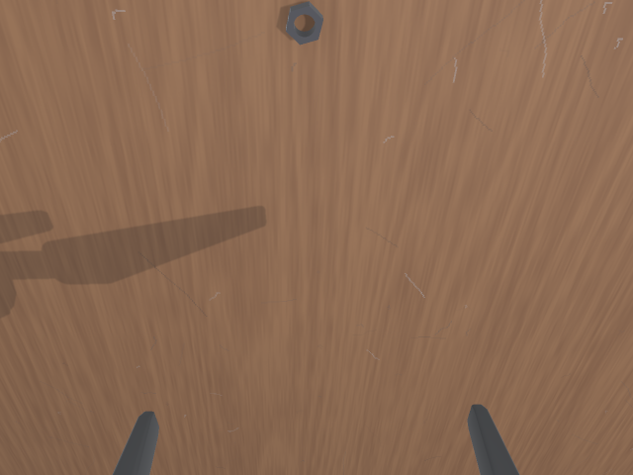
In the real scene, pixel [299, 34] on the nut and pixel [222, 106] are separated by 1.4 in, point to point.
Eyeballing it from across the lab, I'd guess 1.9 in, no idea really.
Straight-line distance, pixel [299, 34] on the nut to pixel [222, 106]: 1.4 in.
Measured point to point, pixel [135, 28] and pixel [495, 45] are 4.2 in apart.
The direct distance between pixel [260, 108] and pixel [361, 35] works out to 1.5 in.
